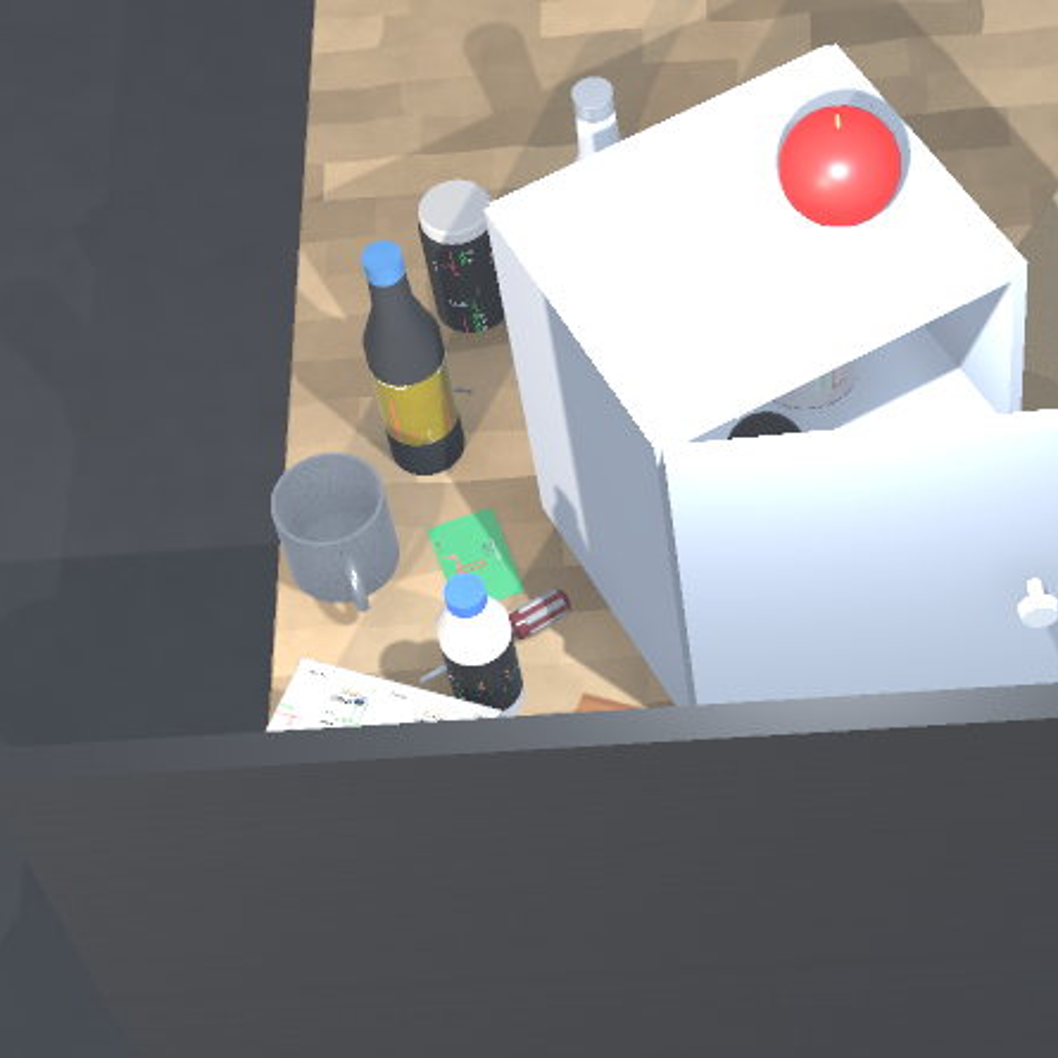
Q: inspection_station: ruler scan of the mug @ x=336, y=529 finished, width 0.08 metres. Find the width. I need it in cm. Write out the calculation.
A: Physical size ≈ 8.0 cm, as given
No estimate is needed, so the answer is 8.0 cm.
